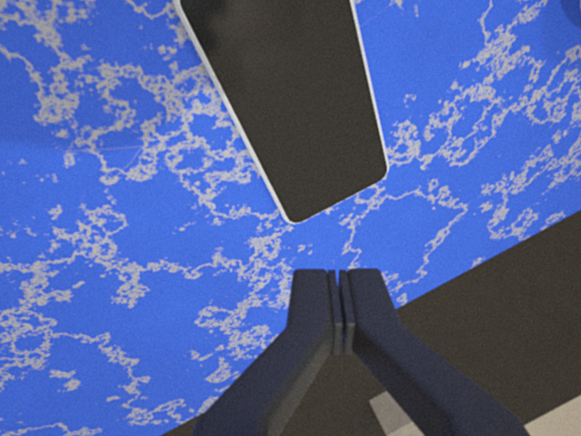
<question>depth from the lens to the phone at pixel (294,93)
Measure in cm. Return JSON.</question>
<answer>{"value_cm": 19.9}</answer>
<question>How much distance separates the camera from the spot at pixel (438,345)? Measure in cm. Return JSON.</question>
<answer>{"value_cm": 220.2}</answer>
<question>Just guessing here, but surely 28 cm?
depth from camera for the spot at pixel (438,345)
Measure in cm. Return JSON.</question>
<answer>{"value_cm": 220.2}</answer>
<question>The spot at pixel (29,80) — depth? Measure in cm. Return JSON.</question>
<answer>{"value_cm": 16.6}</answer>
